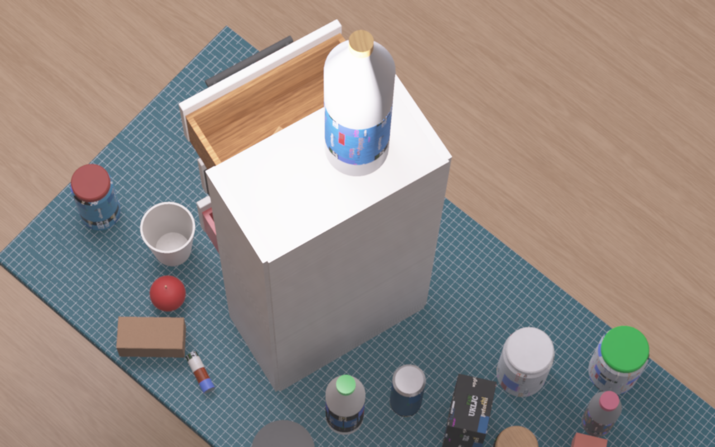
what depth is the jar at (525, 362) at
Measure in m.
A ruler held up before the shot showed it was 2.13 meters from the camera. That's 2.13 meters.
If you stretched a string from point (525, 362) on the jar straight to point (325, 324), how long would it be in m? Straight line: 0.26 meters.
